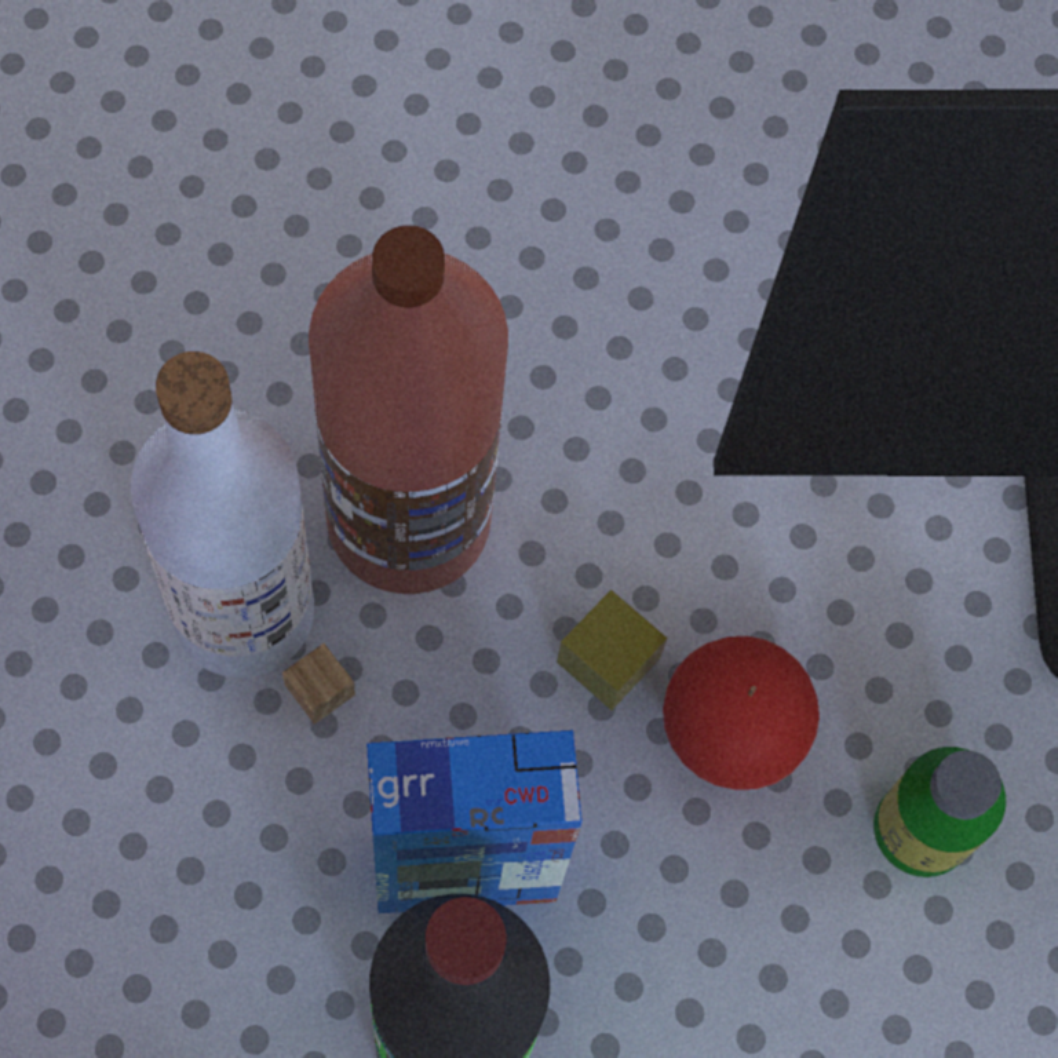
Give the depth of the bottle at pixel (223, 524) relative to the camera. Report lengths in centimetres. 102.2
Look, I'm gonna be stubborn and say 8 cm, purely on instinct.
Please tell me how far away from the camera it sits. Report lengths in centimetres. 102.2
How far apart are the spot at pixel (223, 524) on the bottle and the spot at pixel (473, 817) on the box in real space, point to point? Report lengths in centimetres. 16.8
